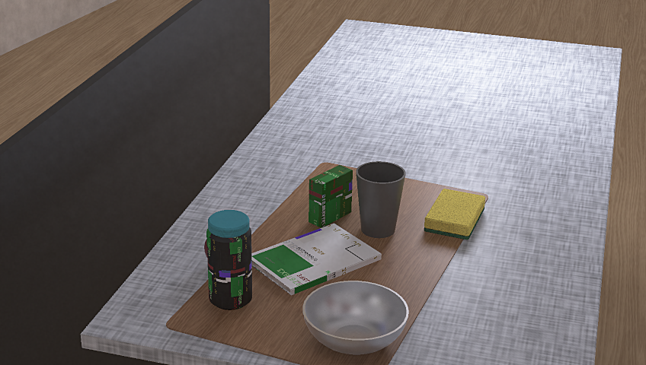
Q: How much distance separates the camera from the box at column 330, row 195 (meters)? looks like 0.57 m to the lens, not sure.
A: 1.7
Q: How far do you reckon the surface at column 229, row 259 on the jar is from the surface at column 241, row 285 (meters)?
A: 0.05
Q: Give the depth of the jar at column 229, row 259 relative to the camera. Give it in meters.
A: 1.45
